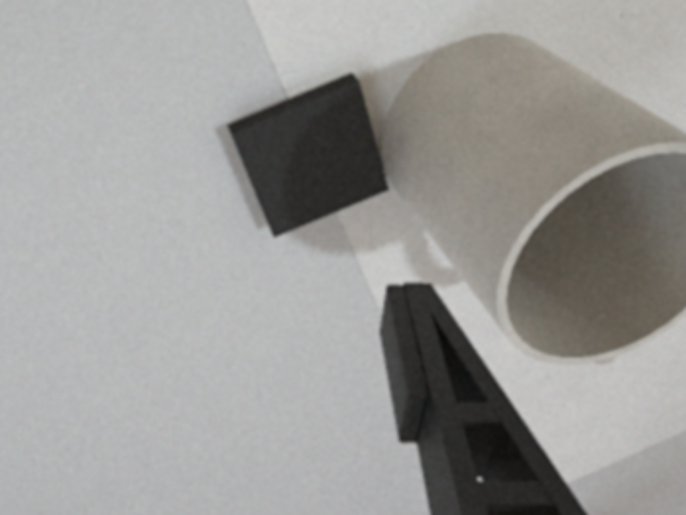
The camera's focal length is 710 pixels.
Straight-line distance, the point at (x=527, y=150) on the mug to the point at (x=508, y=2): 8.3 cm.
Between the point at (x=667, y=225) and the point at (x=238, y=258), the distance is 15.8 cm.
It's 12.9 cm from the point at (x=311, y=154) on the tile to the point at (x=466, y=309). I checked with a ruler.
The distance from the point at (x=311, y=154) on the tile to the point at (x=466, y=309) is 12.9 cm.
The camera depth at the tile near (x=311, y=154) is 26.9 cm.
